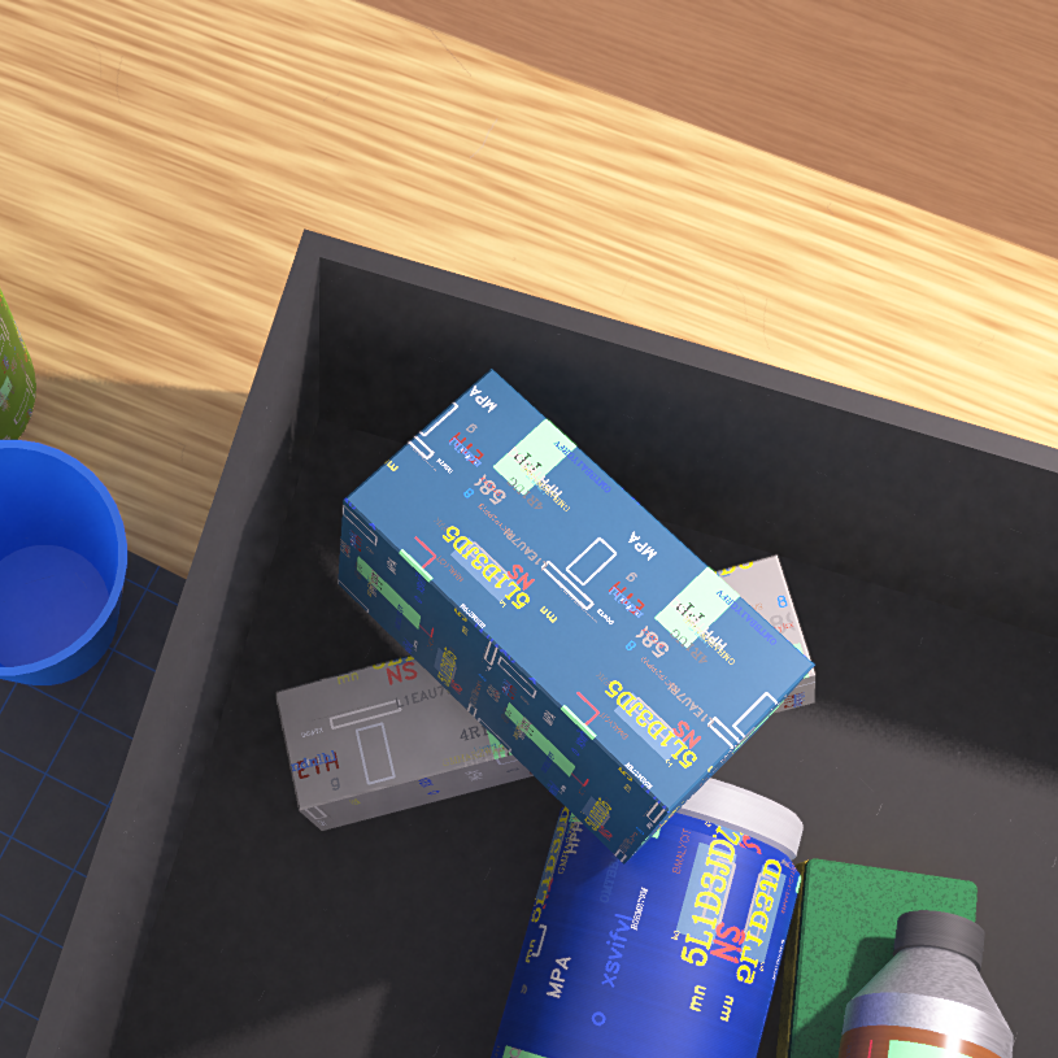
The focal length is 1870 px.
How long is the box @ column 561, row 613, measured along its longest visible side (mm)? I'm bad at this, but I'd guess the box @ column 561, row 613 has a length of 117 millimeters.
139
